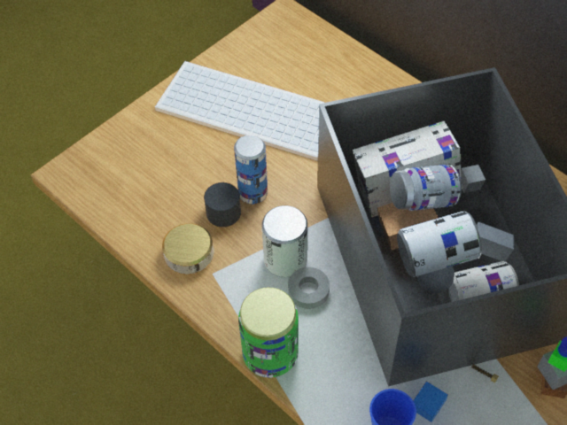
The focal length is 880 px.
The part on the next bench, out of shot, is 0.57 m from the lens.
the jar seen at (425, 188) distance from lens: 1.4 m.
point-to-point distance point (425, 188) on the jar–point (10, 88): 1.9 m.
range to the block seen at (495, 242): 1.4 m.
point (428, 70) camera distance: 1.7 m.
